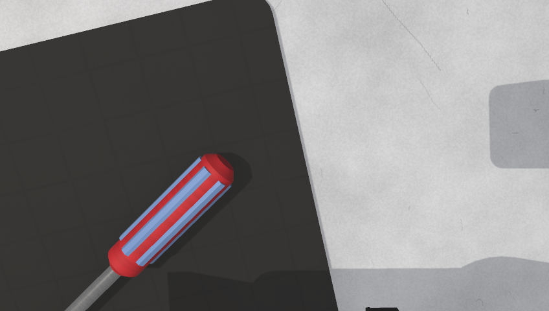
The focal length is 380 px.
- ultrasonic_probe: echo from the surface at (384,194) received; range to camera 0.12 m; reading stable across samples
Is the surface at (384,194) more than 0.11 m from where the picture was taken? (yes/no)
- yes
